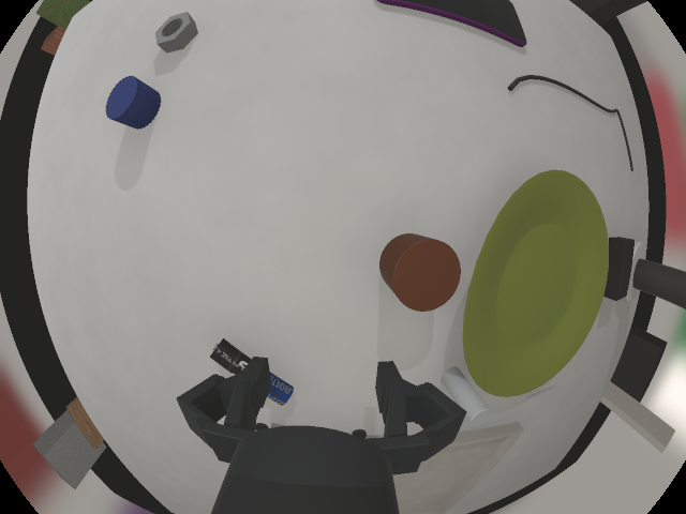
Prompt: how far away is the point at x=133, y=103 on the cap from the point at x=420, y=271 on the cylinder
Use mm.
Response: 216 mm

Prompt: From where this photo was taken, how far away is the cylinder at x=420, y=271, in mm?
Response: 127 mm

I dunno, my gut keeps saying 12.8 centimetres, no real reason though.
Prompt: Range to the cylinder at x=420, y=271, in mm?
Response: 127 mm

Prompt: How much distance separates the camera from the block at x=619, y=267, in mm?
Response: 160 mm

